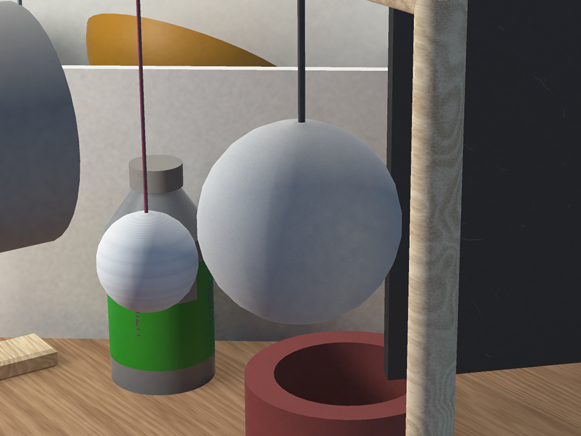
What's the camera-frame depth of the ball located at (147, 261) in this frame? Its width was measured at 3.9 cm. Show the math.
Physical size: about 3.9 cm (your figure)
Edge pixels: (96, 261), (198, 261)
Size in the image = 198 - 96 = 102 px
Focal length: about 1610 px
Depth = focal length * physical size / size in the image = 1610 * 3.9 / 102 = 61.6 cm
